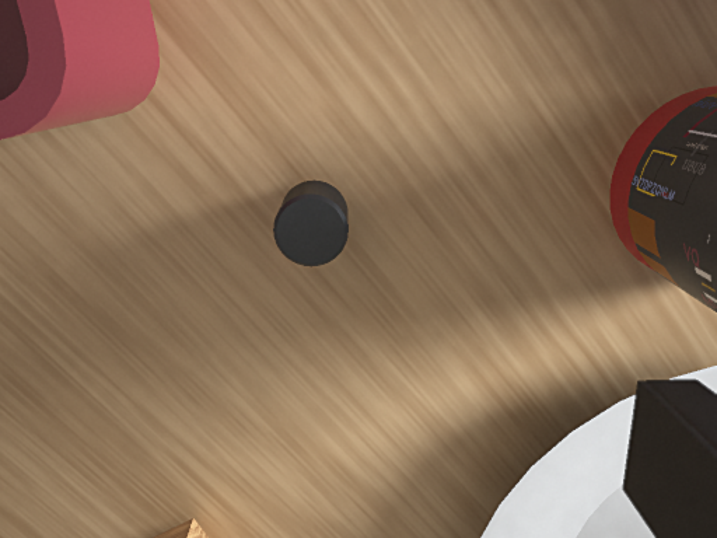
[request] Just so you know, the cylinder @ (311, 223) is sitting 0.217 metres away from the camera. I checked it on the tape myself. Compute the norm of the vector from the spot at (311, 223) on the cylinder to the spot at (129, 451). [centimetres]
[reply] 14.8 cm
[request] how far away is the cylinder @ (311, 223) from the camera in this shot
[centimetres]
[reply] 21.7 cm
